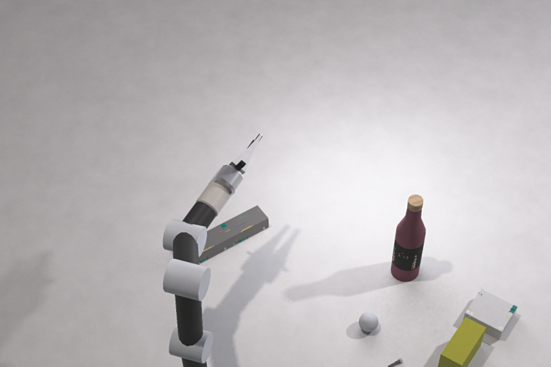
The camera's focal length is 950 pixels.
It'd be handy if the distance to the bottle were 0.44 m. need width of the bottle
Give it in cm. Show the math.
Depth ≈ 189.7 cm
Edge pixels: (395, 235), (424, 240)
Span in pixels = sqrt((424 - 395)^2 + (240 - 235)^2) = 29 px
Physical span = depth * span in pixels / focal length = 189.7 * 29 / 950 = 5.8 cm
